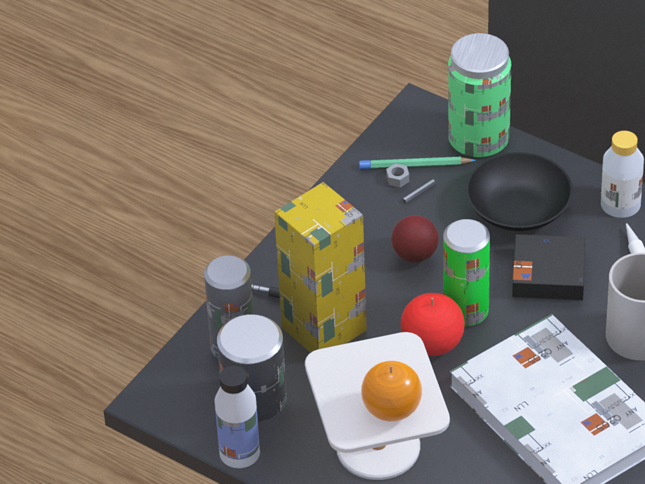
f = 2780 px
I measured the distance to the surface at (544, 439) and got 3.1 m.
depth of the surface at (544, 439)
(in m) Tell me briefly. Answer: Relative to the camera, the surface at (544, 439) sits at a depth of 3.1 m.
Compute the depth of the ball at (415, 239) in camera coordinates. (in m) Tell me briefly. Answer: The camera sees the ball at (415, 239) at a depth of 3.3 m.
